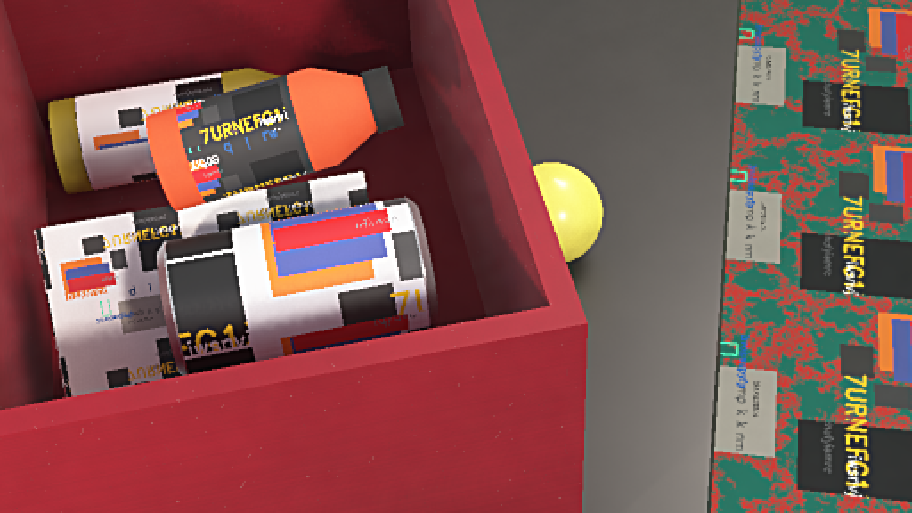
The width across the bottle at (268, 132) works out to 4.7 cm.
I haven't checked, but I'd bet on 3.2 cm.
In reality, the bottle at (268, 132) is 4.7 cm wide.
